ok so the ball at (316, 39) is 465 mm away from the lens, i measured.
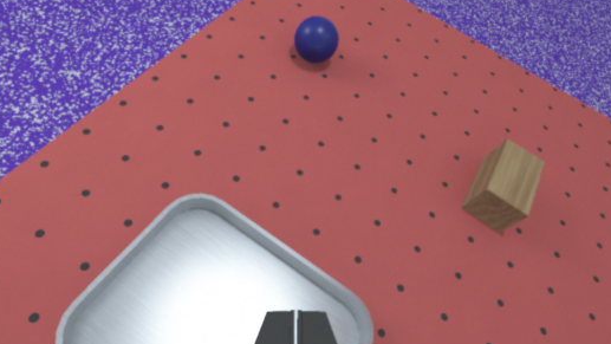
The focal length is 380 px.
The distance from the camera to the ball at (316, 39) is 465 mm.
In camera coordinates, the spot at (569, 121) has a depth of 584 mm.
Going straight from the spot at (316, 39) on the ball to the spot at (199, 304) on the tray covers 323 mm.
